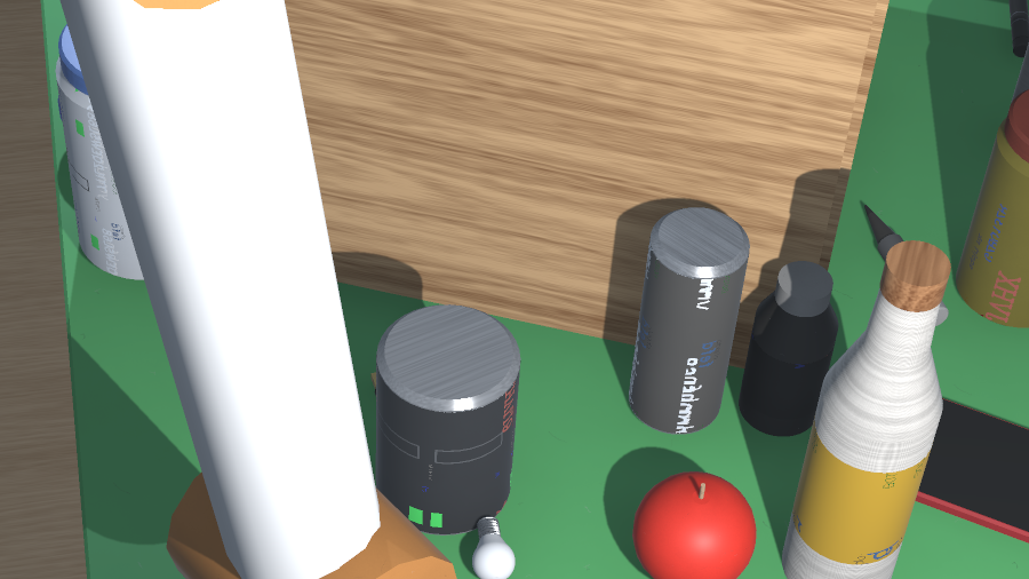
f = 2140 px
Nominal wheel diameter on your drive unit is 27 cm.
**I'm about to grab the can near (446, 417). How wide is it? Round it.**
roughly 7 cm

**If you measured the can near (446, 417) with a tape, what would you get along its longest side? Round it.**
roughly 13 cm

